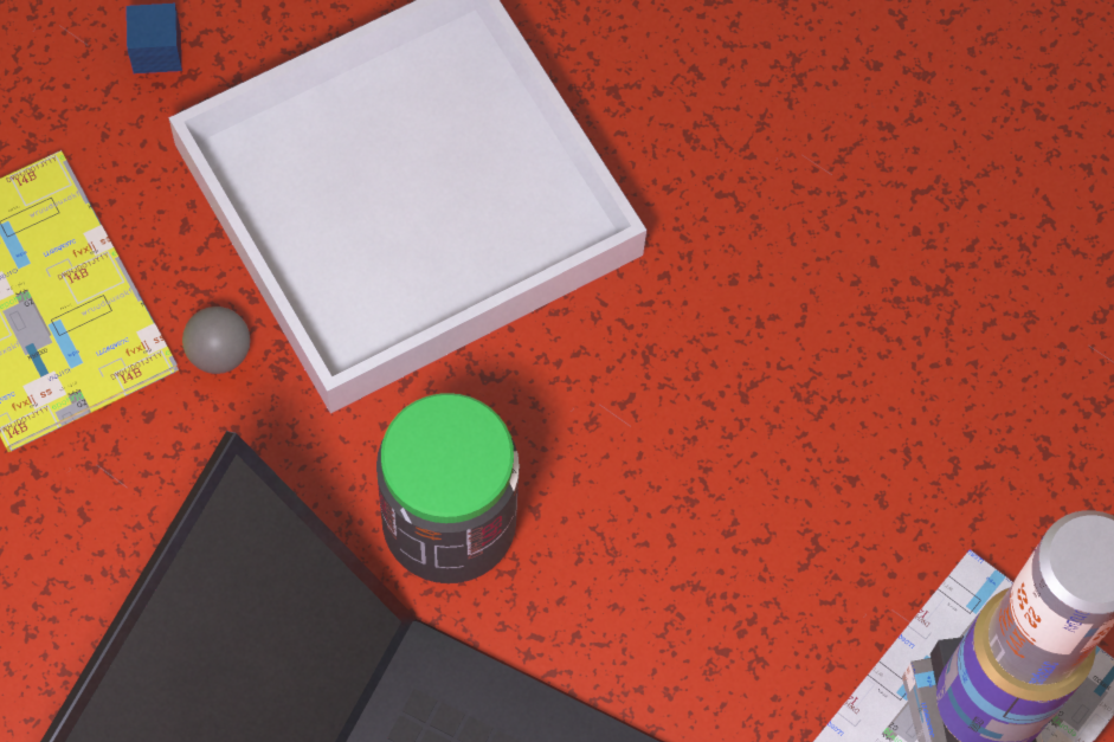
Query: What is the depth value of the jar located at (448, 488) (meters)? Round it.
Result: Looks like 1.42 m.
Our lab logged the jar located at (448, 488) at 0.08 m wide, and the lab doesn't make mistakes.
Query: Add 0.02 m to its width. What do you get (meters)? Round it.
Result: Going by the figure you gave, it's 0.1 m.
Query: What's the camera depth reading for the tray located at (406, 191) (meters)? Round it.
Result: That's 1.59 m.
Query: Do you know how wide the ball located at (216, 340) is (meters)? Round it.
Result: 0.04 m wide.
